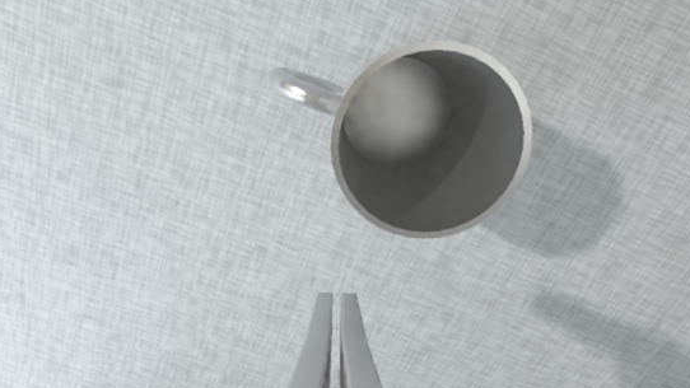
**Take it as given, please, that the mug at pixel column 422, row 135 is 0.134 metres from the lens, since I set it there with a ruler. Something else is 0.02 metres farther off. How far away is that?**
0.154 metres

